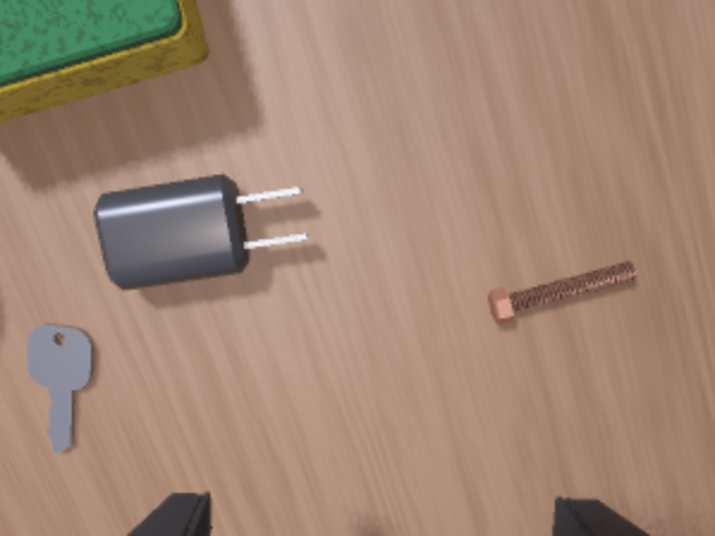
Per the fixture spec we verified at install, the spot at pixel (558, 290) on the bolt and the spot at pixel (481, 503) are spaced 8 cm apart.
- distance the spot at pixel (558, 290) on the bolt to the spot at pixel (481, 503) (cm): 8
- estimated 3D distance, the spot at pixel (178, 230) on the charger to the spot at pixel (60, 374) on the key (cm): 7.1
